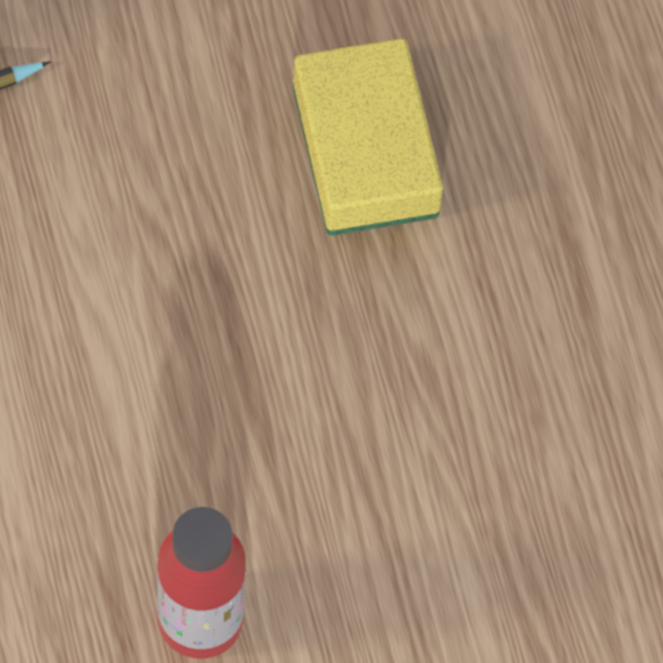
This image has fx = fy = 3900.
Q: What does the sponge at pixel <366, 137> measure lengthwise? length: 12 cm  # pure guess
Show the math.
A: Distance from the camera ~ 214.8 cm
Opposite edges: (347, 47), (388, 225)
Size in pixels = sqrt((388 - 347)**2 + (225 - 47)**2) = 183 px
True size = distance from the camera * size in pixels / focal length = 214.8 * 183 / 3900 = 10.1 cm
